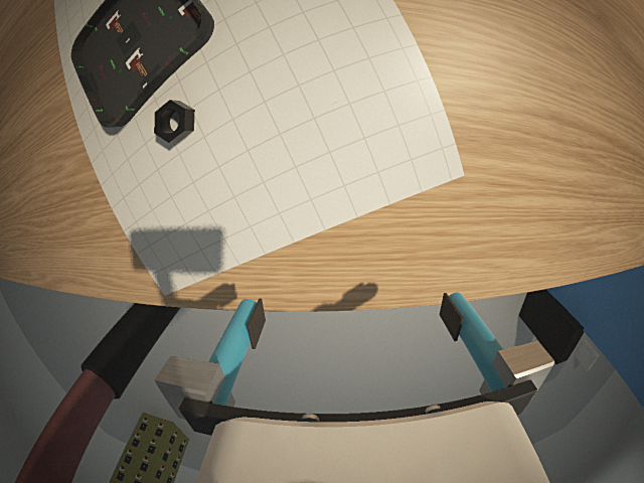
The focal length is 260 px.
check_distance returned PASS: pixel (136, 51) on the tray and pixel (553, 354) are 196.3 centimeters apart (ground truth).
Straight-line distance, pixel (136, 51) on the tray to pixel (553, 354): 196.3 centimeters.
